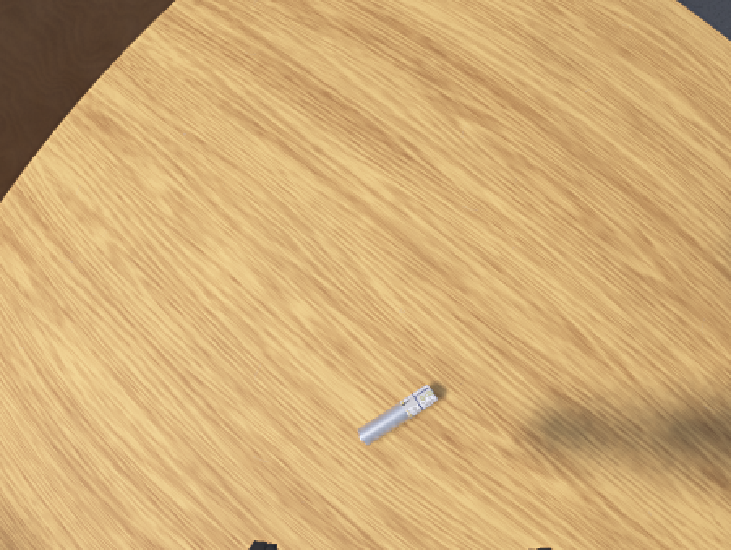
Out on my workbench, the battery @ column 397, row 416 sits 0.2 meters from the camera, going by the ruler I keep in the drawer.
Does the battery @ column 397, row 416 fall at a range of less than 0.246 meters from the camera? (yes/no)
Yes.
